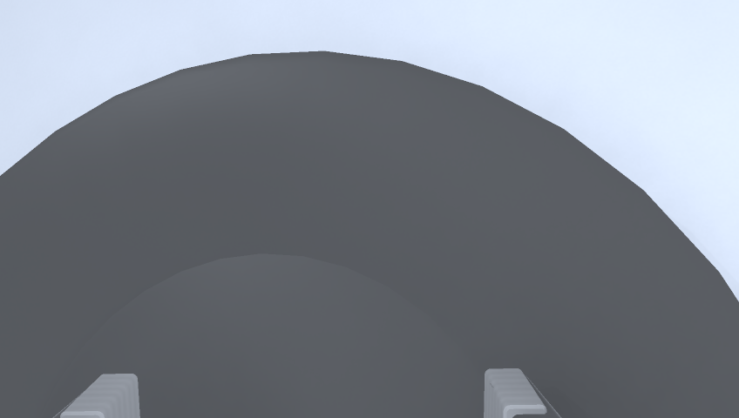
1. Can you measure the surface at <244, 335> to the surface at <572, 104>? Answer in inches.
4
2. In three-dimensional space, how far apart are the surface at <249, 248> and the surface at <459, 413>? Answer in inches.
2.7
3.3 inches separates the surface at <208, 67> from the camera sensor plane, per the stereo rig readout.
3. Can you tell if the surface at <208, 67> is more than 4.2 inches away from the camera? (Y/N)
N.
